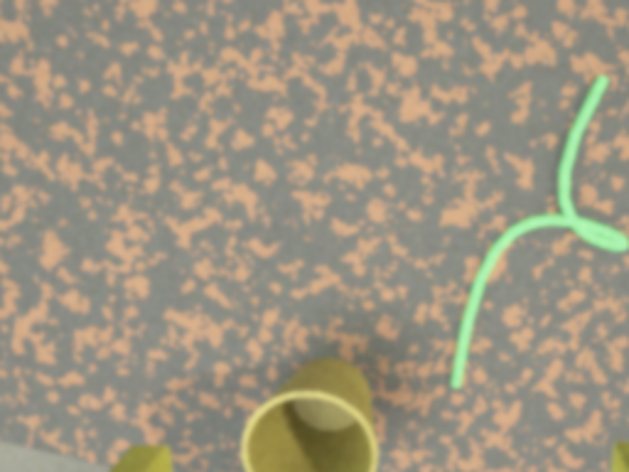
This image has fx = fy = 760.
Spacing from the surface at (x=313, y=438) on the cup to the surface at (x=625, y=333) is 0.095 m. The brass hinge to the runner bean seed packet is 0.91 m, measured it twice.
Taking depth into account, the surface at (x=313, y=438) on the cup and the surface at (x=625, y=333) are 0.095 m apart.
